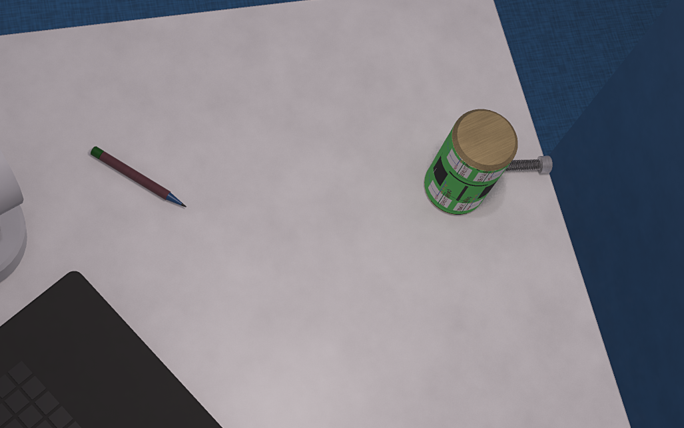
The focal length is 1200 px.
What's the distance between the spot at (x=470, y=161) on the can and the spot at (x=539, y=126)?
about 1265 millimeters
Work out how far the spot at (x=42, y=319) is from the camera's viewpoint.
about 1130 millimeters
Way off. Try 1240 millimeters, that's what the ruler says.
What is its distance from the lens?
1240 millimeters
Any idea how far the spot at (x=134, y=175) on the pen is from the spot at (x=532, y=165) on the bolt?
about 459 millimeters
